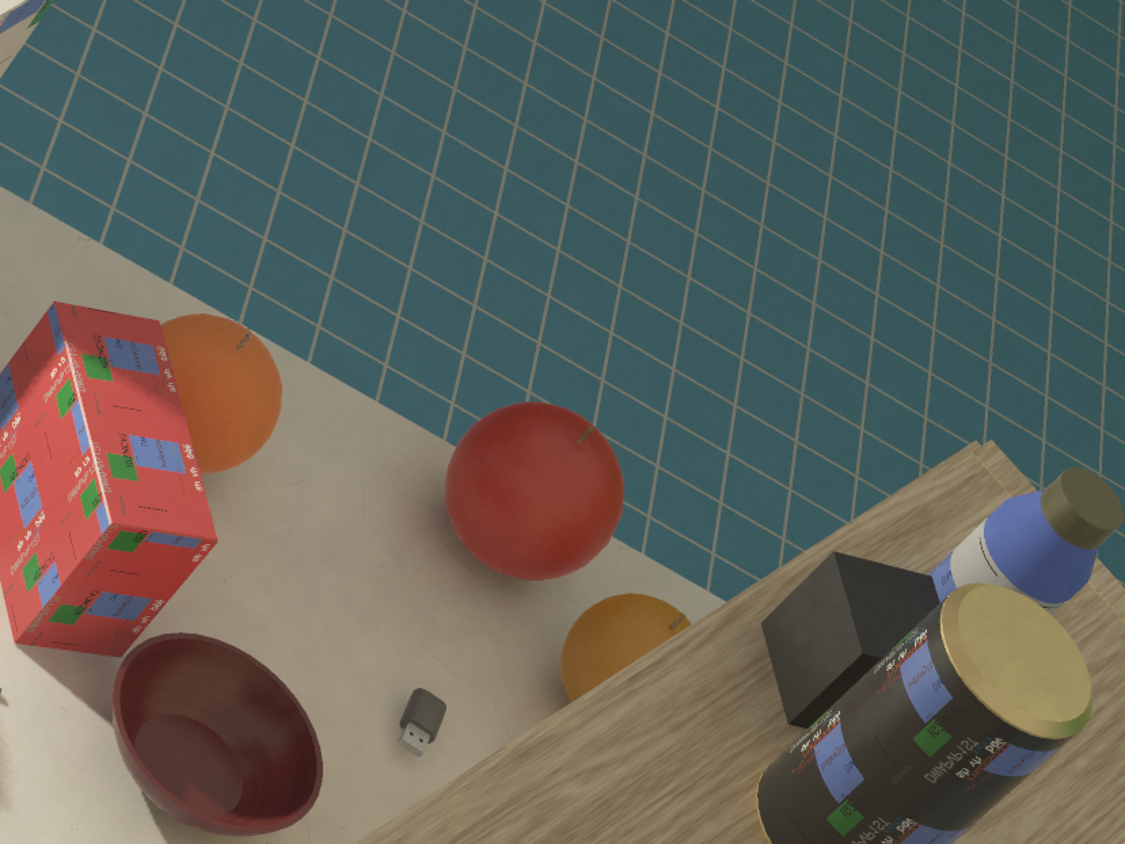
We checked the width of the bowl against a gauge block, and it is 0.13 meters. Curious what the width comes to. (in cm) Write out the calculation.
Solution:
Physical size ≈ 13.0 cm (given)
There's nothing to calculate: the width is 13.0 cm.
